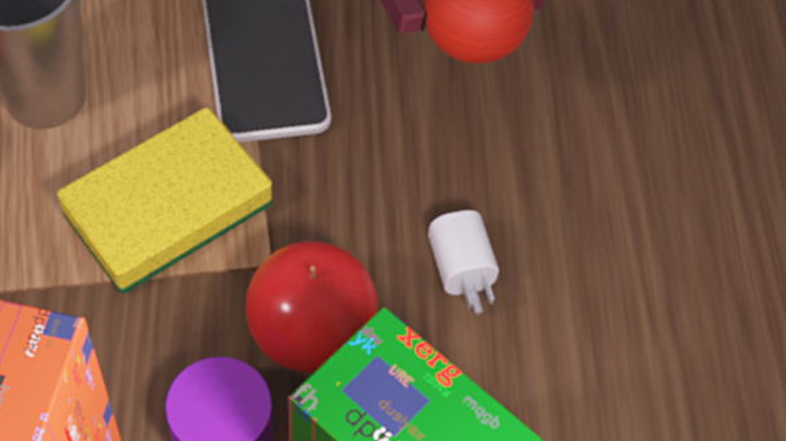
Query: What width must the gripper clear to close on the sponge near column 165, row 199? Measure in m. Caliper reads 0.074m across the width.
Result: 0.074m
